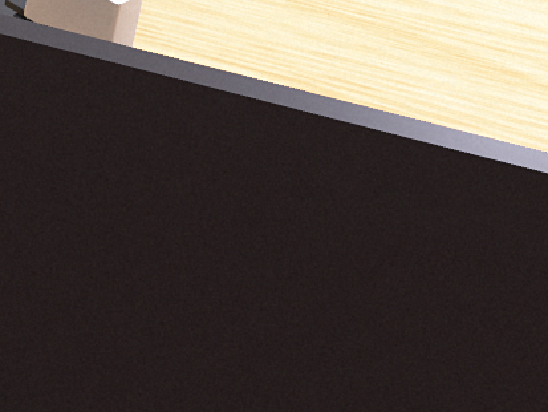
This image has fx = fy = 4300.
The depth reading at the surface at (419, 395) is 2.62 metres.
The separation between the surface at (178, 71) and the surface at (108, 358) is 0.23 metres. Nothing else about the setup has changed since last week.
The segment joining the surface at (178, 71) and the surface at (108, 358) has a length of 0.23 metres.
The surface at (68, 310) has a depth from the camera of 2.69 metres.
